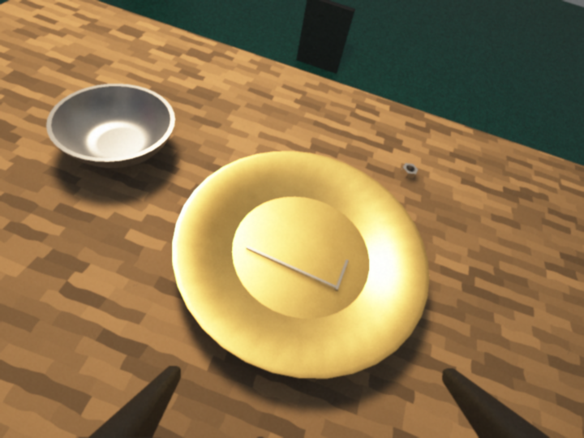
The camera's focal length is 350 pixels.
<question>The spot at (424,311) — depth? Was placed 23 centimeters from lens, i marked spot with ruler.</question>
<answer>23 centimeters</answer>
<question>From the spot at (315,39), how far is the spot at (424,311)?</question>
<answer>roughly 190 centimeters</answer>
